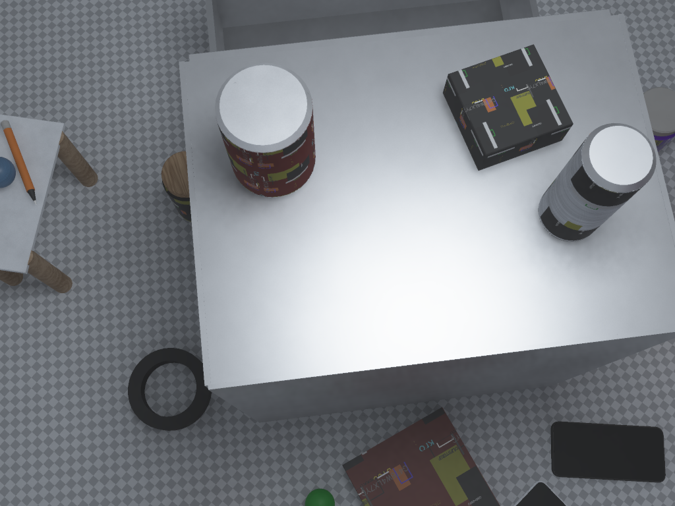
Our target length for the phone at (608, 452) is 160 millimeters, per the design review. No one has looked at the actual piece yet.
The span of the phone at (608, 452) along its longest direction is 153 millimeters.
